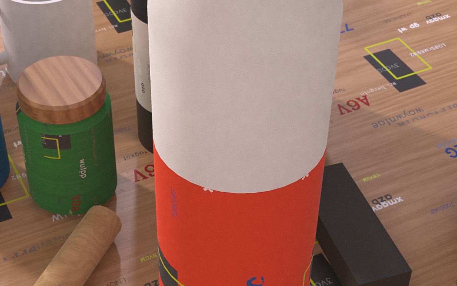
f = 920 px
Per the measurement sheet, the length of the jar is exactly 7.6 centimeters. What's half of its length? 3.8 centimeters.
